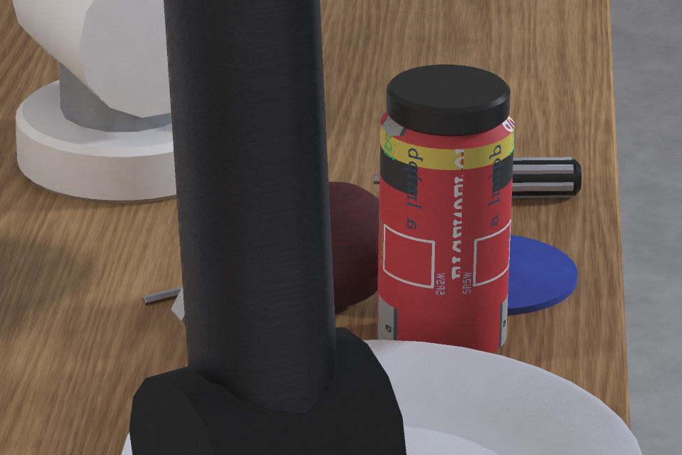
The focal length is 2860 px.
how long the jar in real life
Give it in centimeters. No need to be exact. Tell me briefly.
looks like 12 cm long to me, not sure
The longest visible dimension of the jar is 14 cm.
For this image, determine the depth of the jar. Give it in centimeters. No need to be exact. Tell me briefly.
The jar has a depth from the camera of 142 cm.
